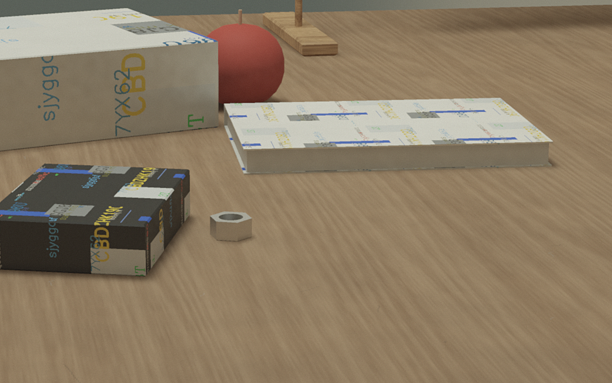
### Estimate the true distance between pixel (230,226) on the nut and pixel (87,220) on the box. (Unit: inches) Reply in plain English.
The distance from pixel (230,226) on the nut to pixel (87,220) on the box is 3.4 in.

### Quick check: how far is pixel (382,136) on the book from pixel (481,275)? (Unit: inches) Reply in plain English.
The vector from pixel (382,136) on the book to pixel (481,275) has a length of 9 in.

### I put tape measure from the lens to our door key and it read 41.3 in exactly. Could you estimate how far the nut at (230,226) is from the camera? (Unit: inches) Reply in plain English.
The z-distance from the camera to the nut at (230,226) is 33.3 in.

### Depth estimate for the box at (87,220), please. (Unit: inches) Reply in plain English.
The z-distance from the camera to the box at (87,220) is 31.2 in.

